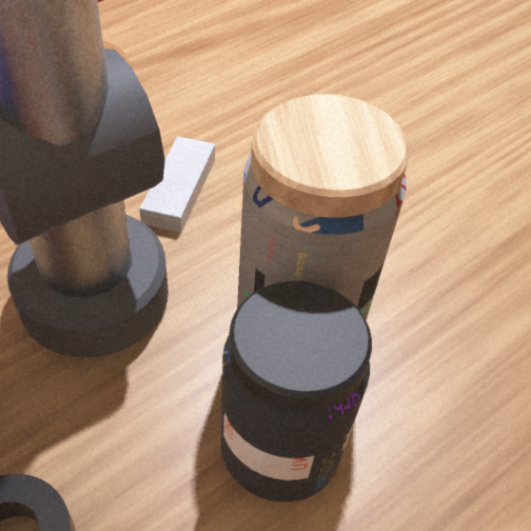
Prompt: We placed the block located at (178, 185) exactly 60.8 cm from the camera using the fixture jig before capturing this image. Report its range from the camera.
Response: 60.8 cm.

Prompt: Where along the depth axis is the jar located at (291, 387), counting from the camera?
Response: Roughly 34 cm.

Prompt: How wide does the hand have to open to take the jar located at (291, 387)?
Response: Roughly 7.7 cm.

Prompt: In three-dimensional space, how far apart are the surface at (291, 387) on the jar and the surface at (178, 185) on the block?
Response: Roughly 31.3 cm.

